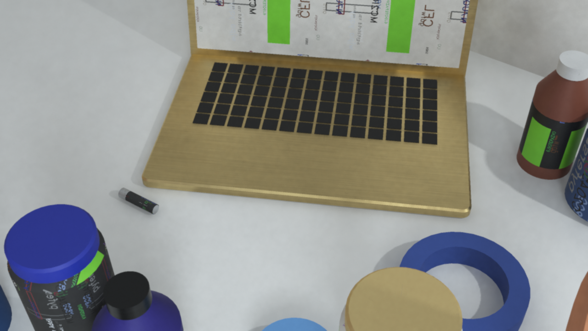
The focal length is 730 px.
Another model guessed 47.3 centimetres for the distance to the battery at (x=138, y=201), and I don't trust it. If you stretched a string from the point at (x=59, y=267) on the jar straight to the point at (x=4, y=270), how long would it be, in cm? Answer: About 21.3 centimetres.
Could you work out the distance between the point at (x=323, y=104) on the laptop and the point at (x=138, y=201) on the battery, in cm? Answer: About 23.4 centimetres.
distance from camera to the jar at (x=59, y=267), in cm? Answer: About 48 centimetres.
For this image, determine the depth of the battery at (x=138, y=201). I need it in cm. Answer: About 70.9 centimetres.
